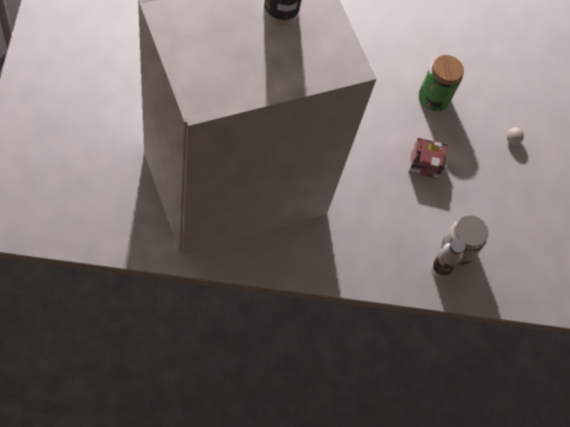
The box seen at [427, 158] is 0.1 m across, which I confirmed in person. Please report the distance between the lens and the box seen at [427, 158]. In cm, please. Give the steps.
Actual size = 10.0 cm (given)
Edge pixels: (411, 154), (444, 162)
Apparent size = sqrt((444 - 411)**2 + (162 - 154)**2) = 34 px
Focal length ~ 940 px
Distance = focal length * actual size / apparent size = 940 * 10.0 / 34 = 276.5 cm
